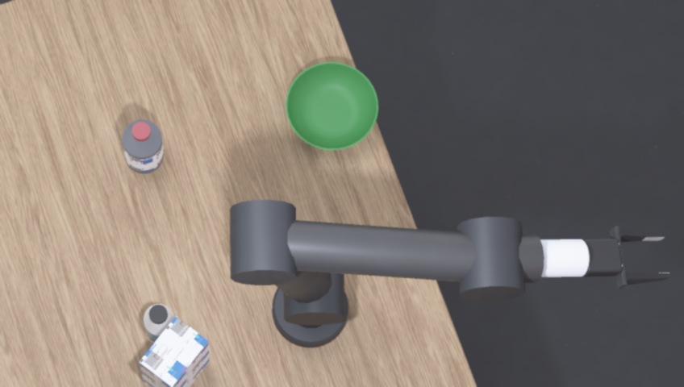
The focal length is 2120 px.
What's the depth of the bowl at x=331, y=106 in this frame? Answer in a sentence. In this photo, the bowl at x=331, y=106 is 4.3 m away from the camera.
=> I'll go with the given 4.3 m.
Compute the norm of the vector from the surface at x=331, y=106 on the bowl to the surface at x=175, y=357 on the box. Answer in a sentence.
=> I get 0.67 m.
